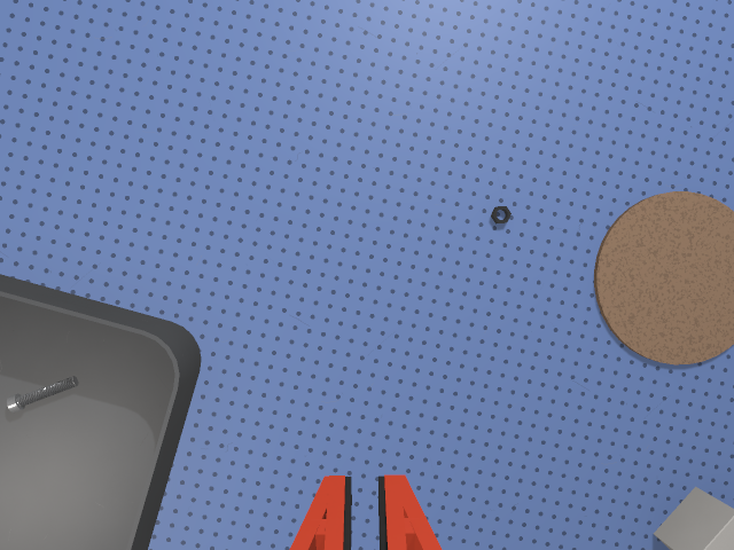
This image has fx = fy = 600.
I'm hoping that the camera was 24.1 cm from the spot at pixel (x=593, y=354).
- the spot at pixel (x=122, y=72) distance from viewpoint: 33.9 cm
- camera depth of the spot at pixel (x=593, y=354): 36 cm
